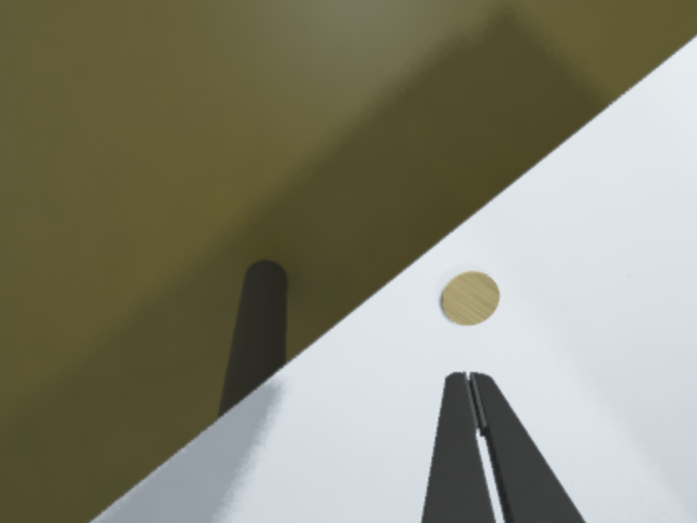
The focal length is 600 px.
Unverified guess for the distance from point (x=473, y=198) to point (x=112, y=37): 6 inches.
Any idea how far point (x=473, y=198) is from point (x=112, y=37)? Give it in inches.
roughly 29 inches
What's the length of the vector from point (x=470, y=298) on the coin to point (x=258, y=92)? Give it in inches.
roughly 37 inches
